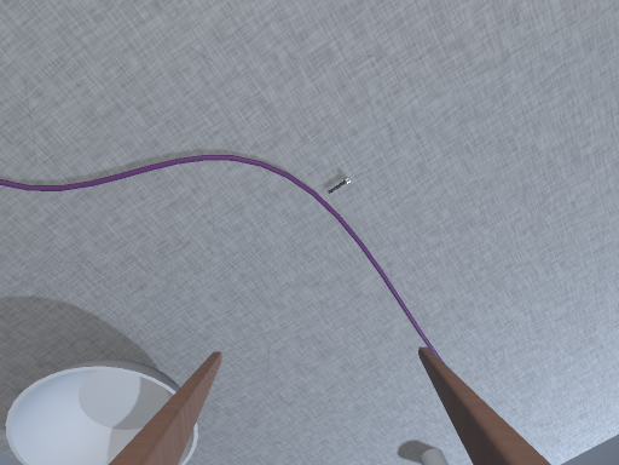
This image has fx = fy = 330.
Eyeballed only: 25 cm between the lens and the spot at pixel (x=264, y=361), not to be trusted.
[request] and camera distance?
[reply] 28.8 cm from the camera.
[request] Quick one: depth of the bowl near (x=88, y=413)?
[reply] 27.9 cm or so.
